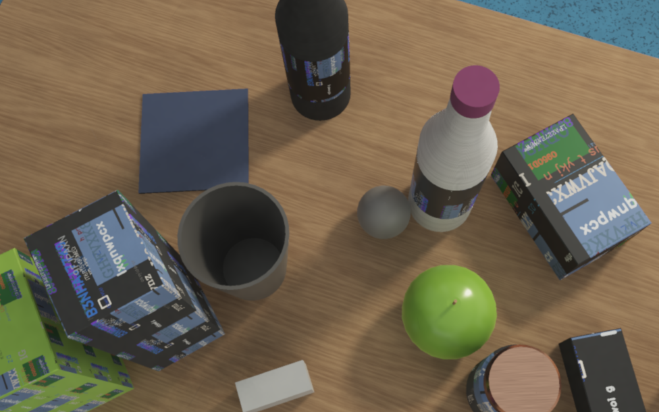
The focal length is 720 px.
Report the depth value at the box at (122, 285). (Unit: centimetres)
45 cm.
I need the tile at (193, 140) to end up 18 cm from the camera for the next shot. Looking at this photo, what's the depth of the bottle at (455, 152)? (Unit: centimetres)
52 cm.
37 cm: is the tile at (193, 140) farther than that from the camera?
Yes.
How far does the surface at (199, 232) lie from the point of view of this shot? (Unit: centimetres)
60 cm.
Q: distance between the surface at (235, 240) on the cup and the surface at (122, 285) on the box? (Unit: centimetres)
22 cm.
